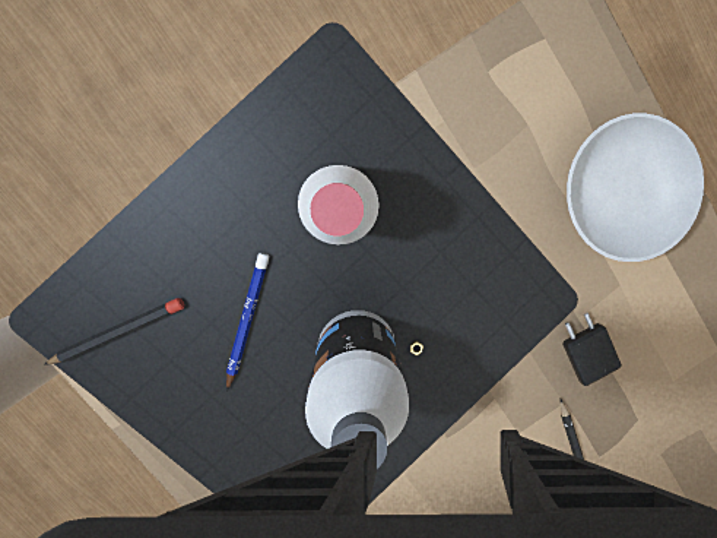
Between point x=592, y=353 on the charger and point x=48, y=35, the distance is 112.2 cm.
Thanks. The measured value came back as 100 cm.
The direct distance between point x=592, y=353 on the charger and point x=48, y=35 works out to 100 cm.
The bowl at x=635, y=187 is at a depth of 35.9 cm.
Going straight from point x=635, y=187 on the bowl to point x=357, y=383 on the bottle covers 26.1 cm.
